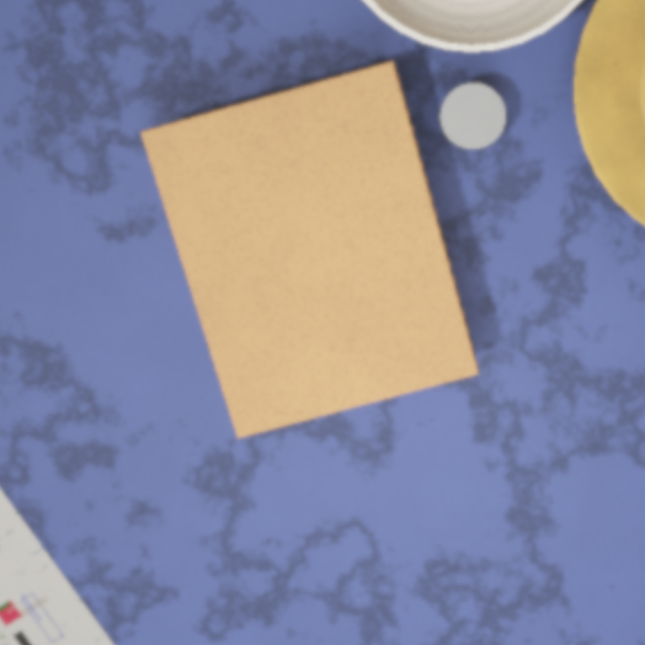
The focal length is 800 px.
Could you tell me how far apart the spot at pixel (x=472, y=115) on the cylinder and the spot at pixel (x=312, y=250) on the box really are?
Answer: about 10.6 cm
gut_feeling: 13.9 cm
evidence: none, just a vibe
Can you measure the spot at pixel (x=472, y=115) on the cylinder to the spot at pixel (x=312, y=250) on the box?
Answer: about 10.6 cm
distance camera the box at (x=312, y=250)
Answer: about 40.6 cm
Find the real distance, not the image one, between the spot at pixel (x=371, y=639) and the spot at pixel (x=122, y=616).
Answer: about 14.7 cm
